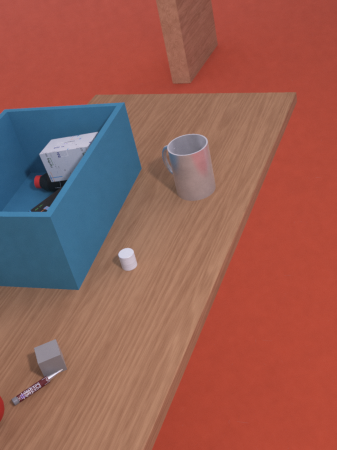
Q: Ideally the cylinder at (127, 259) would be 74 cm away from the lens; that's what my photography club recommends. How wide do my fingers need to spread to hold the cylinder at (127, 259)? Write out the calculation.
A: Depth ≈ 111.7 cm
Endpoints: (120, 261), (135, 257)
Size in pixels = sqrt((135 - 120)^2 + (261 - 257)^2) = 16 px
Focal length ≈ 610 px
True size = depth * size in pixels / focal length = 111.7 * 16 / 610 = 2.9 cm
